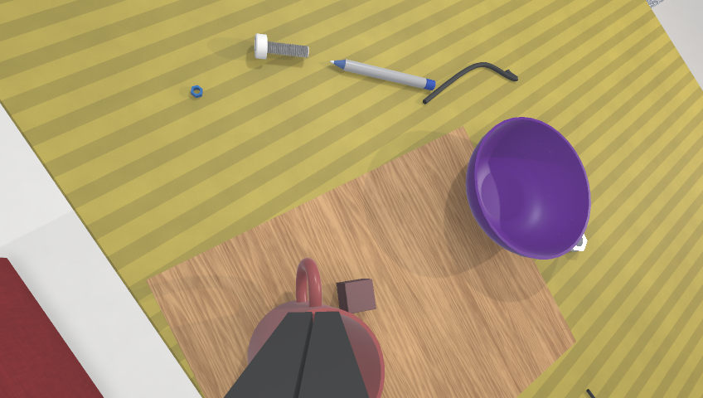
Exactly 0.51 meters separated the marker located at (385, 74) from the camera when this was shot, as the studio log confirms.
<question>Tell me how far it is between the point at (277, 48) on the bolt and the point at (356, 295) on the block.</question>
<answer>~0.311 meters.</answer>
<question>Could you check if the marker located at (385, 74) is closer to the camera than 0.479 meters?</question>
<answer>No.</answer>
